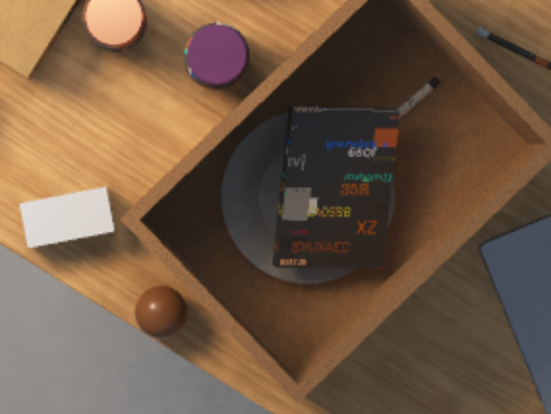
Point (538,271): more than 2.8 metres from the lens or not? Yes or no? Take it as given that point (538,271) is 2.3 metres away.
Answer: No.
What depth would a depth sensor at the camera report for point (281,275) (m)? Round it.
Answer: Approx. 2.3 metres.
